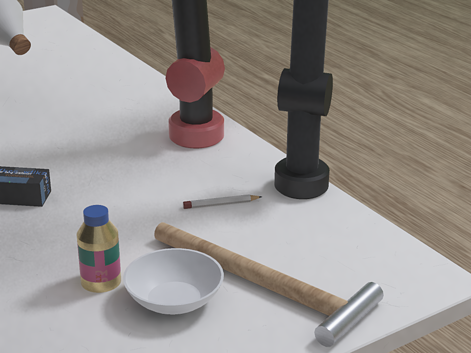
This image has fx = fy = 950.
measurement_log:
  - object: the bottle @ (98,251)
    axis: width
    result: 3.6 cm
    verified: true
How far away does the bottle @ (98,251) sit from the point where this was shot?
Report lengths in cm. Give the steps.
Physical span ≈ 3.6 cm (your figure)
Edges: (78, 250), (118, 247)
Span in the image = √((118 − 78)² + (250 − 247)²) = 40 px
Depth = focal length × physical span / span in the image = 950 × 3.6 / 40 = 85.5 cm
